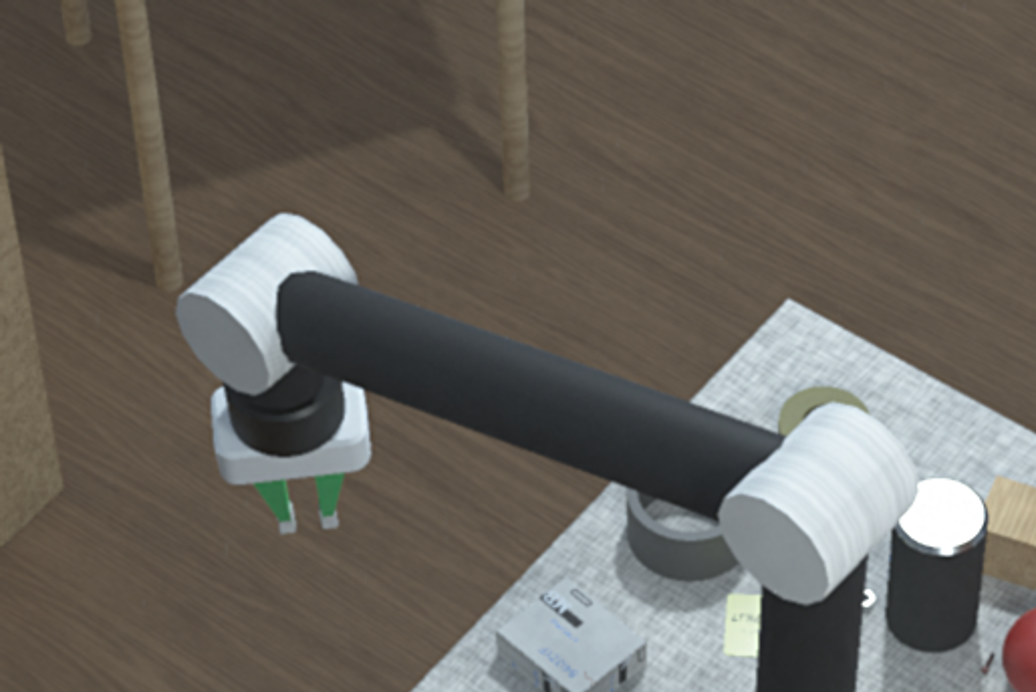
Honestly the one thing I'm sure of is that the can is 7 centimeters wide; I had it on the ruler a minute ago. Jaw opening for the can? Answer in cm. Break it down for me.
Real size = 7.0 cm (your figure)
So the width is 7.0 cm.
